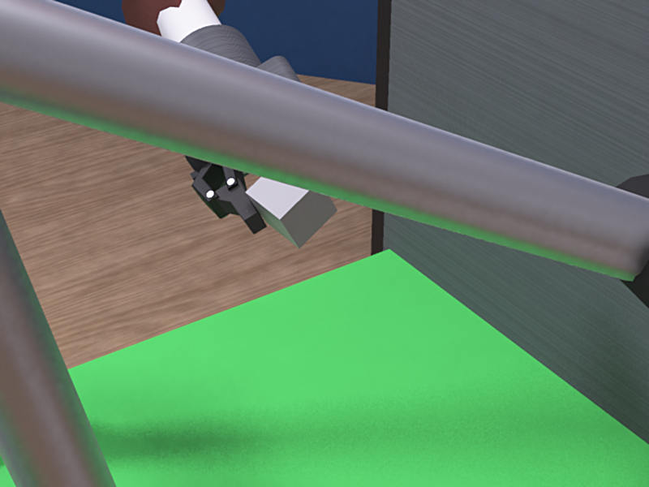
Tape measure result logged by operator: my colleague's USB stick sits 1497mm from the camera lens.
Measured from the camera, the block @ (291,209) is 691mm away.
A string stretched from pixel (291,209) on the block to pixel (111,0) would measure 3221mm.
